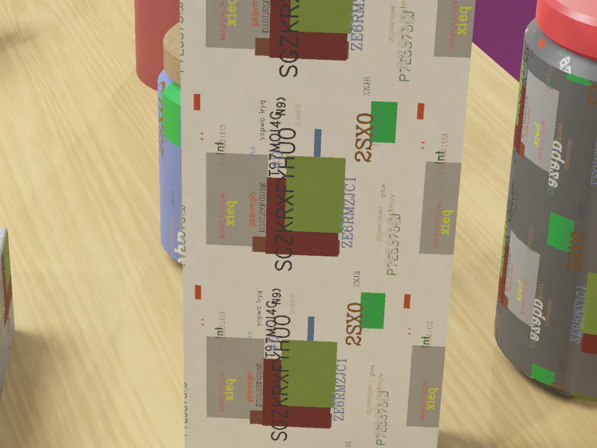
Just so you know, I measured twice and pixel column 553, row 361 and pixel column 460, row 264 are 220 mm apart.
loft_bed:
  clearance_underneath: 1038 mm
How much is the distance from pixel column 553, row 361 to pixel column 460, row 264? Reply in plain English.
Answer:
Straight line: 220 mm.
